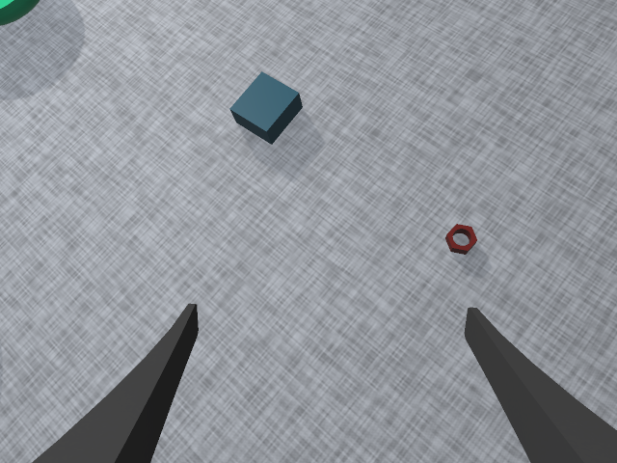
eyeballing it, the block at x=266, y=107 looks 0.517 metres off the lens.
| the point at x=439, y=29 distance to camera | 0.297 metres |
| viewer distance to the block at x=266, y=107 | 0.277 metres |
